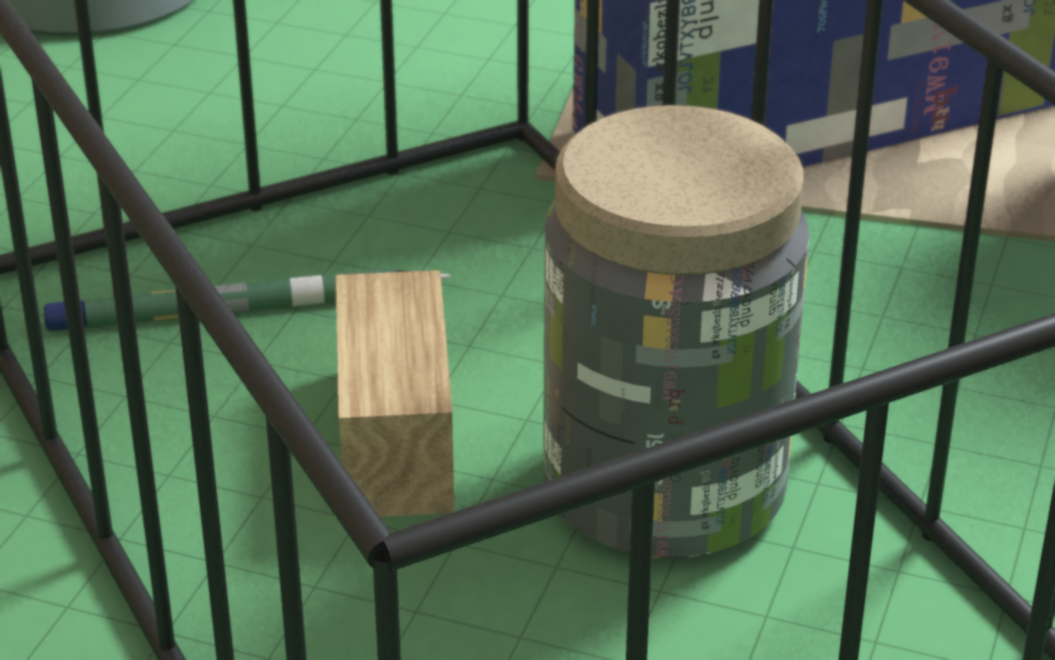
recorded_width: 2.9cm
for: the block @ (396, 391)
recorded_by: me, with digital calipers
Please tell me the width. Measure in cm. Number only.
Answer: 2.9
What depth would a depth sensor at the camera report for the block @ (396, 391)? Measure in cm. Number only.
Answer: 57.7
